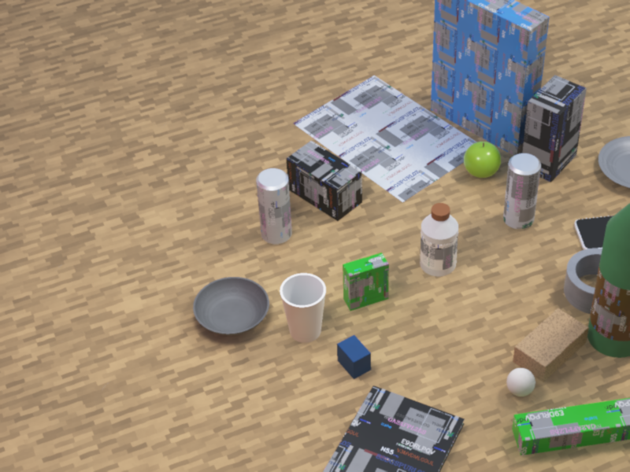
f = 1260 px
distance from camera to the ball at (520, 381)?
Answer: 1.88 meters
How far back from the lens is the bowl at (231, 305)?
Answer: 2.06 meters
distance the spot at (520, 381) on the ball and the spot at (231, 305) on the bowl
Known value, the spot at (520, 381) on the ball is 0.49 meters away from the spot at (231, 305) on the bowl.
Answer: 0.49 meters
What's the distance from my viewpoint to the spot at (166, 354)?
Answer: 2.01 meters
